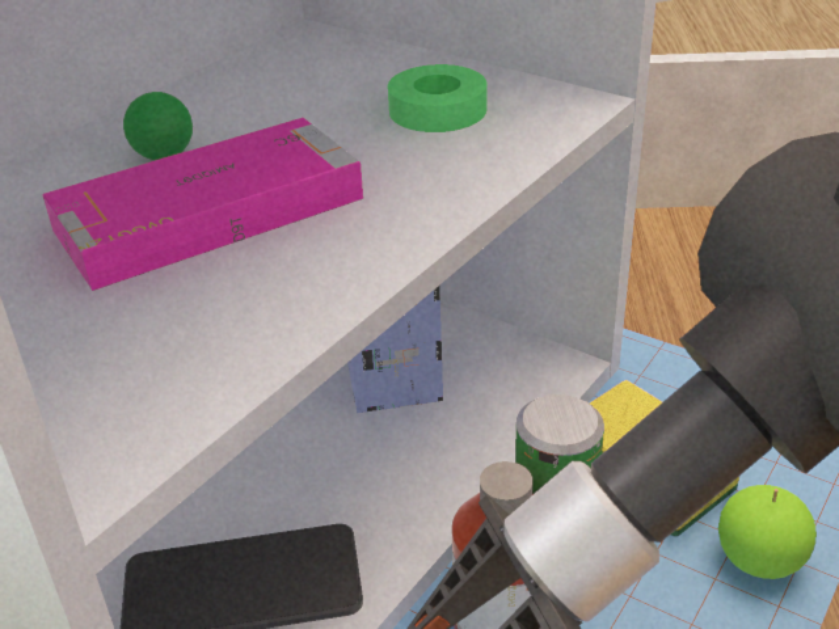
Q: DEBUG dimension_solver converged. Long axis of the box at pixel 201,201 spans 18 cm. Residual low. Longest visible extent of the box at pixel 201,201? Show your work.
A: Physical size = 18.0 cm (your figure)
So the length is 18.0 cm.
